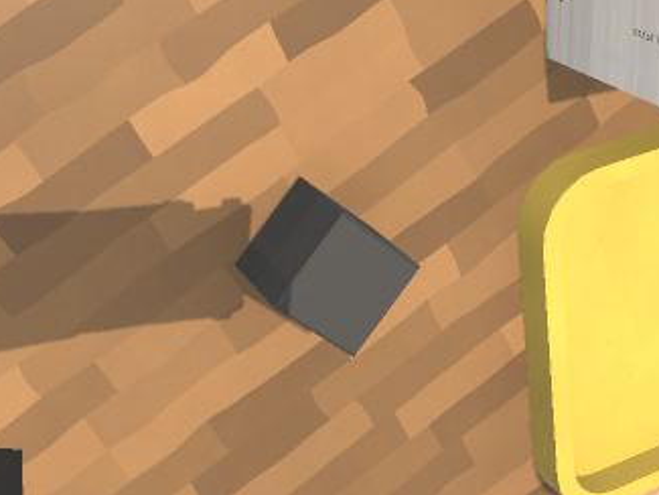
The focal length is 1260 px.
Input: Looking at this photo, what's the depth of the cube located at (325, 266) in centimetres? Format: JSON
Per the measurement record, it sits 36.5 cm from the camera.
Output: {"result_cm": 36.5}
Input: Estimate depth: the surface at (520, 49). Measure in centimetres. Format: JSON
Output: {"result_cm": 40.6}
